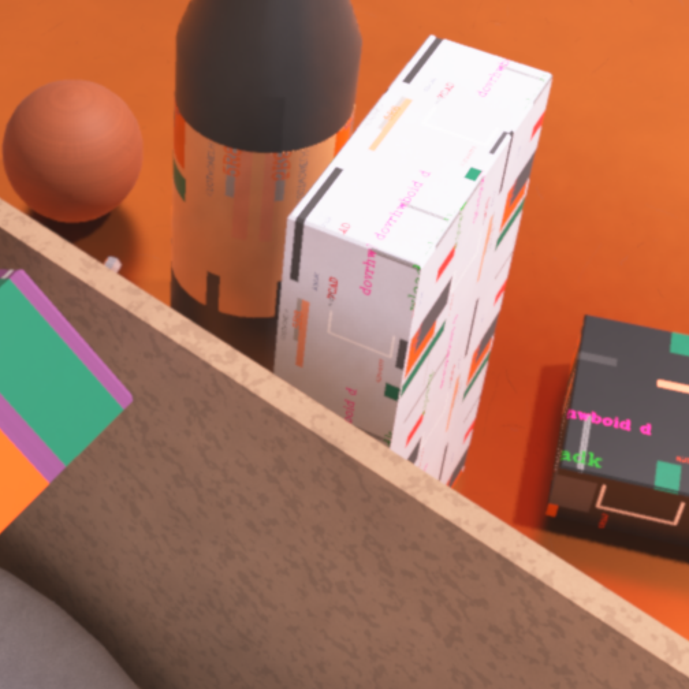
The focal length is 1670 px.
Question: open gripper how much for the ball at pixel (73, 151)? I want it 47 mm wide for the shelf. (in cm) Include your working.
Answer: Depth ≈ 65.6 cm
Endpoints: (9, 181), (135, 118)
Apparent size = √((135 − 9)² + (181 − 118)²) = 141 px
Physical size = depth × apparent size / focal length = 65.6 × 141 / 1670 = 5.5 cm
